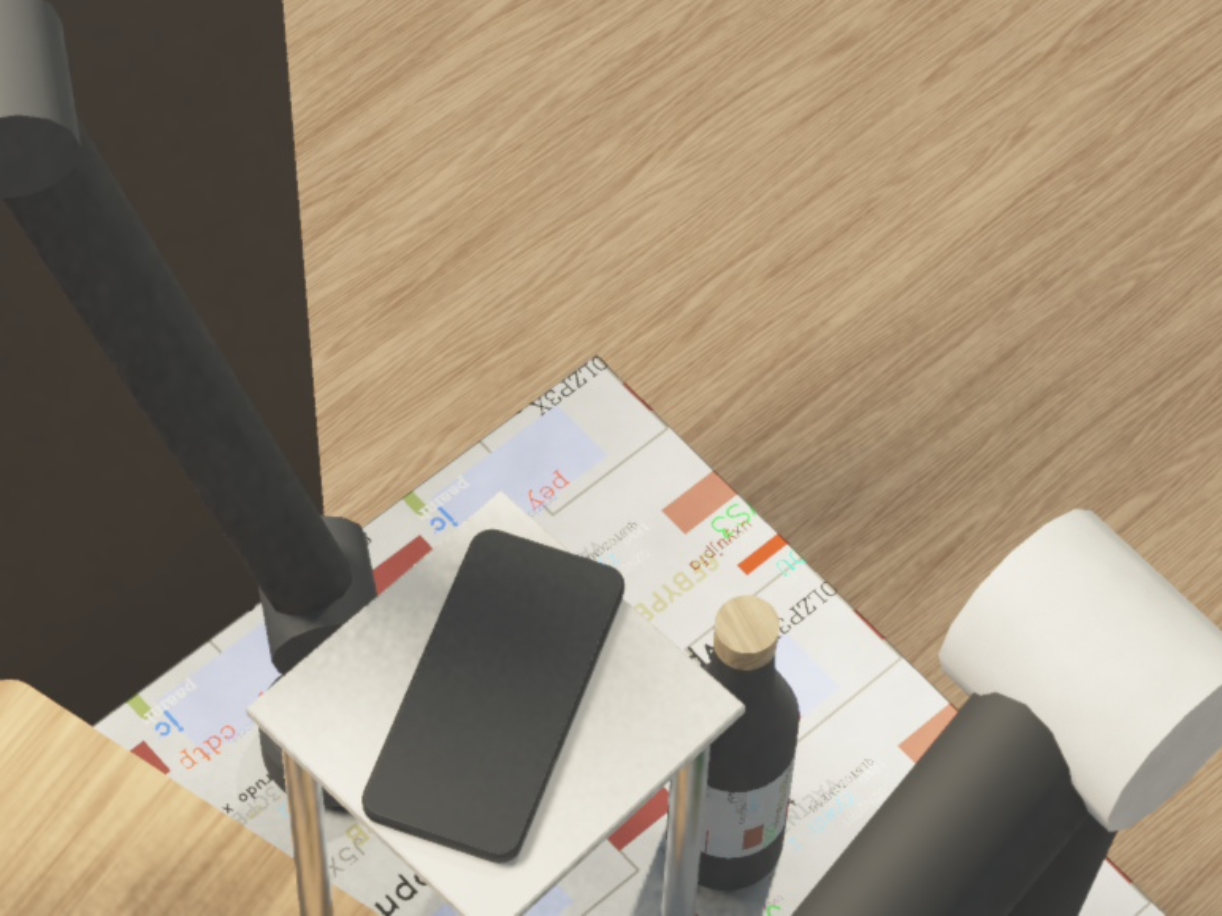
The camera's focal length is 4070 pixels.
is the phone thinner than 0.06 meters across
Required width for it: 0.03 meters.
No
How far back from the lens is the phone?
1.78 meters
